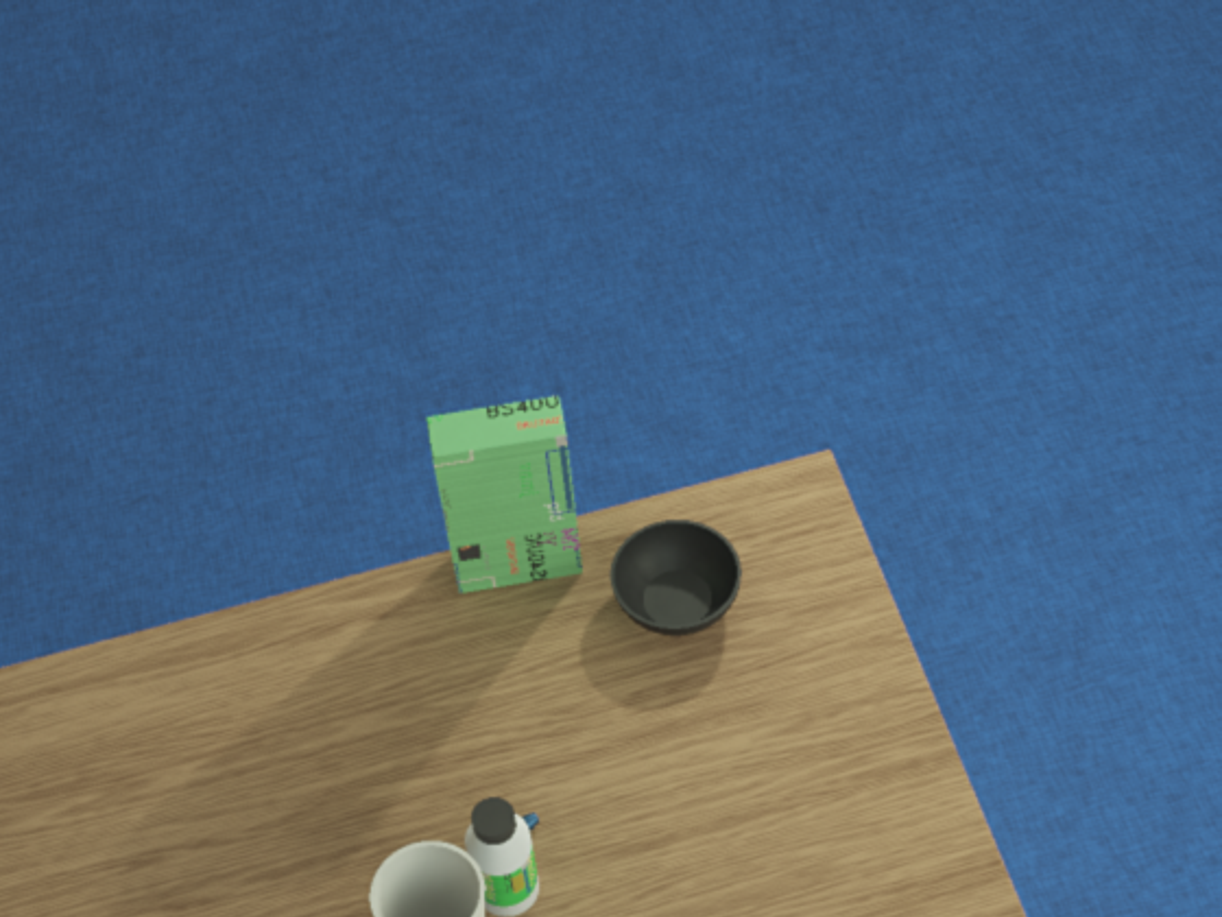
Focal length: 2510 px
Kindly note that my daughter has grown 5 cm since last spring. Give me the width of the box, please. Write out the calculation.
Distance ≈ 182.6 cm
Edges: (443, 505), (570, 484)
Size in pixels = √((570 - 443)² + (505 - 484)²) = 129 px
Real size = distance × size in pixels / focal length = 182.6 × 129 / 2510 = 9.4 cm
